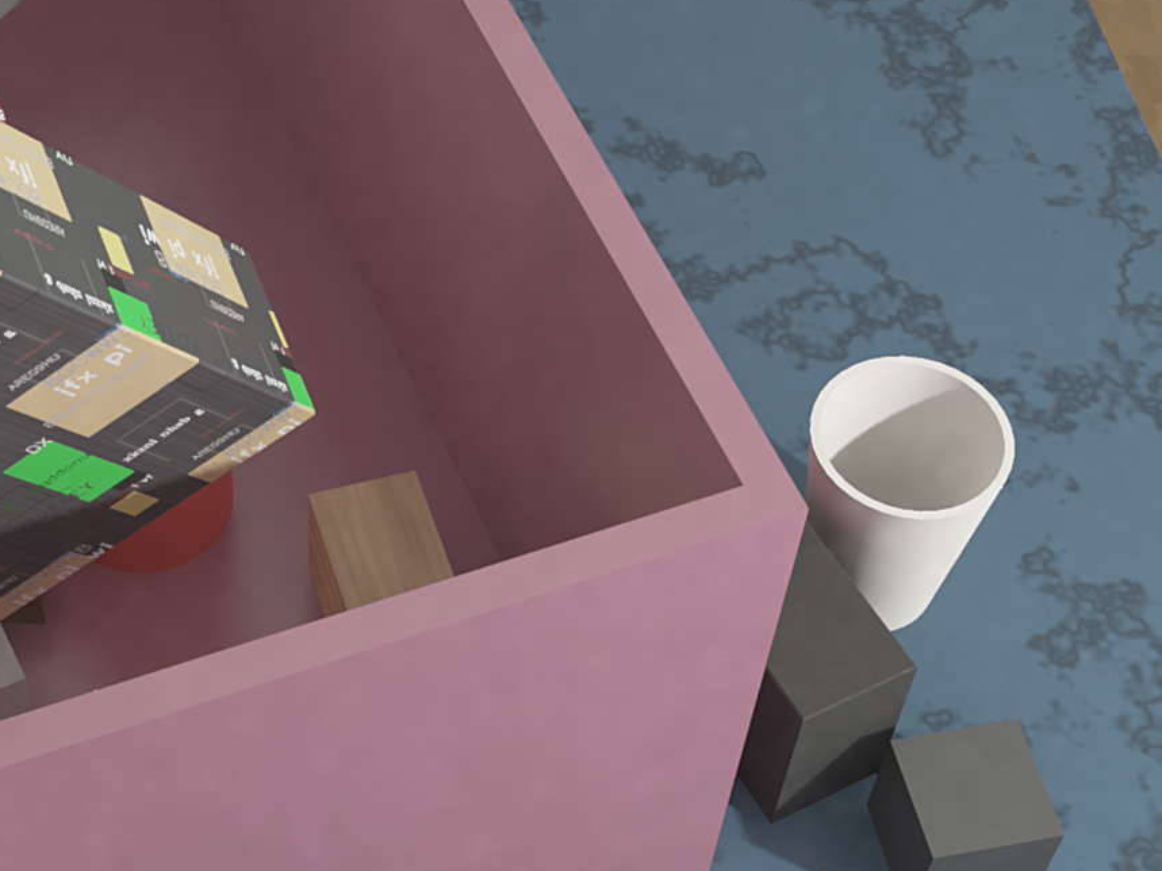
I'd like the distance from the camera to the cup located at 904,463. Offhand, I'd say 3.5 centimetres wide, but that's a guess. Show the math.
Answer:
Actual size ~ 6.4 cm
Edge pixels: (810, 429), (973, 531)
Size in the image = sqrt((973 - 810)**2 + (531 - 429)**2) = 192 px
Focal length ~ 2520 px
Distance from the camera = focal length * actual size / size in the image = 2520 * 6.4 / 192 = 84.0 cm
